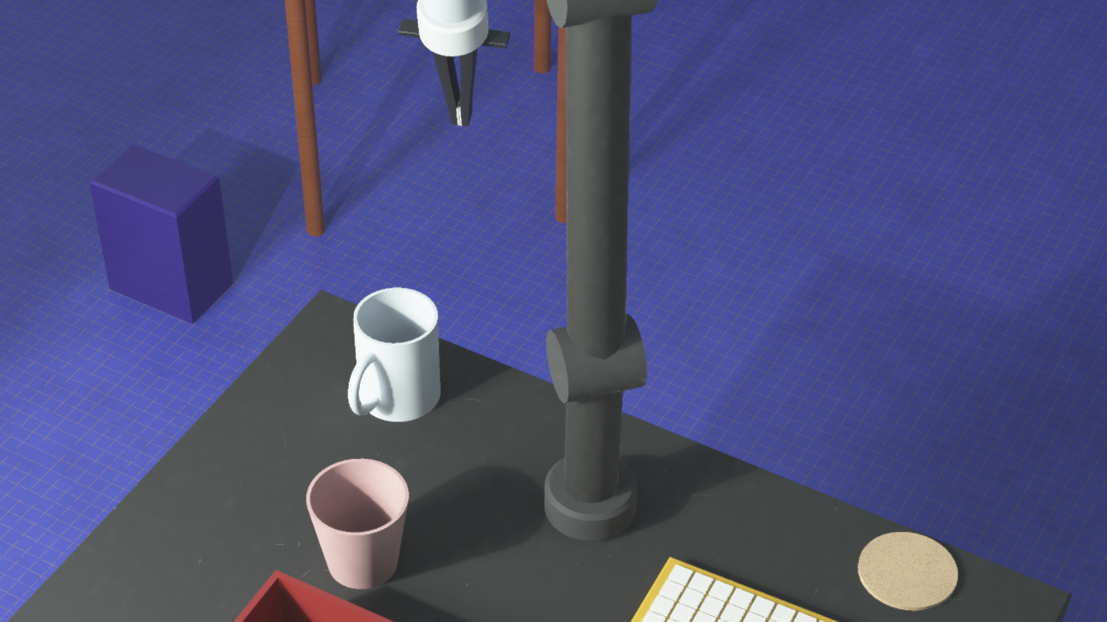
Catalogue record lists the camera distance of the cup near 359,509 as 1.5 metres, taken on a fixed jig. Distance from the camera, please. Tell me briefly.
1.5 metres from the camera.
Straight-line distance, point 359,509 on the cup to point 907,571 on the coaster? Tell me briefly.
0.4 metres
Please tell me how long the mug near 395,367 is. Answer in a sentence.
It's 0.1 metres long.
